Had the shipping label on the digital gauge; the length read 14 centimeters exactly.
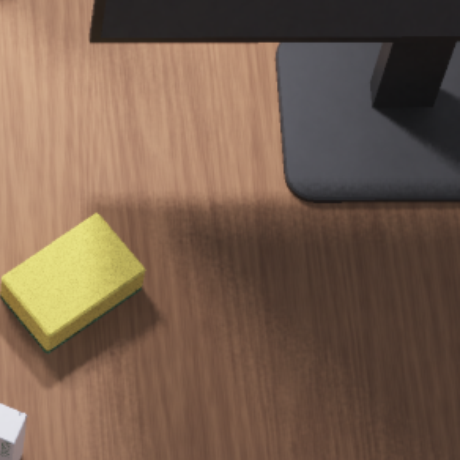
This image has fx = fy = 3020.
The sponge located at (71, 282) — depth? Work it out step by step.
Physical size: about 11.2 cm
Edges: (19, 319), (125, 246)
Size in pixels = sqrt((125 - 19)^2 + (319 - 246)^2) = 129 px
Depth = focal length * physical size / size in pixels = 3020 * 11.2 / 129 = 262.2 cm
